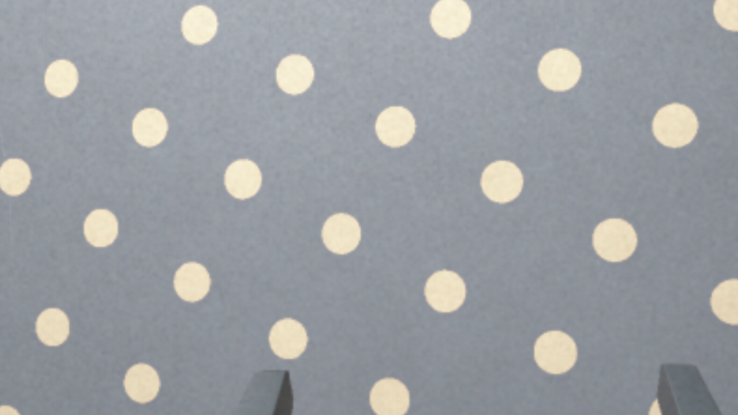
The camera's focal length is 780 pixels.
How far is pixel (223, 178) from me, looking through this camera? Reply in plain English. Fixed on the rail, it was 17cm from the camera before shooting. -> 17cm, as you mentioned.
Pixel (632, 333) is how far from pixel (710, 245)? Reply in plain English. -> 2cm
